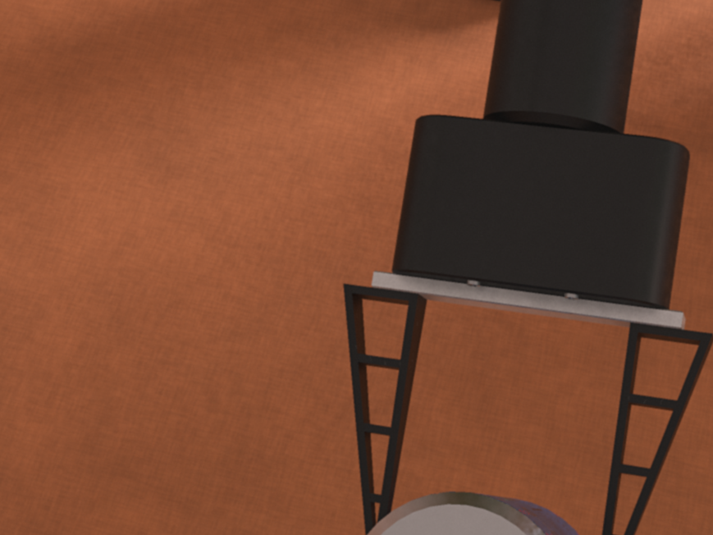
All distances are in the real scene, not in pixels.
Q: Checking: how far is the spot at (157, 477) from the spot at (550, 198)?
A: 14 inches
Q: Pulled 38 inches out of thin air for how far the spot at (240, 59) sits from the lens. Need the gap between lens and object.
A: 39.8 inches
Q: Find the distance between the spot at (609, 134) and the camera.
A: 22.7 inches
